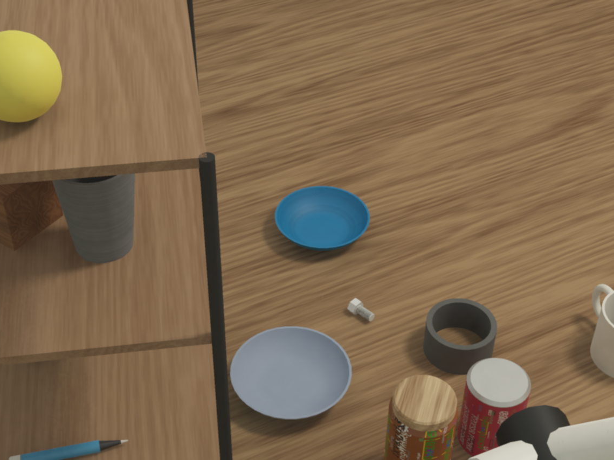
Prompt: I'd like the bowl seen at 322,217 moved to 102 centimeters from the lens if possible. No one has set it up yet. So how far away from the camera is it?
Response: Approx. 159.4 centimeters.

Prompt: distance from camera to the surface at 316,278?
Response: Approx. 150.2 centimeters.

